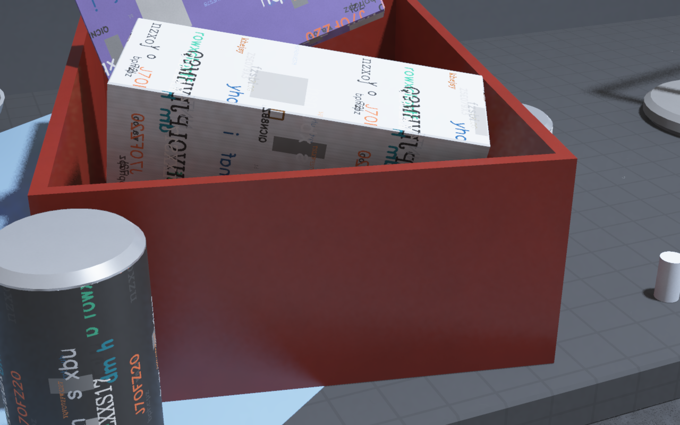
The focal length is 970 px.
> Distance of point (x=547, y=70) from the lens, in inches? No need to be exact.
About 39 inches
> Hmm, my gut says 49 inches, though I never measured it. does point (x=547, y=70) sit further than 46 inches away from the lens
No
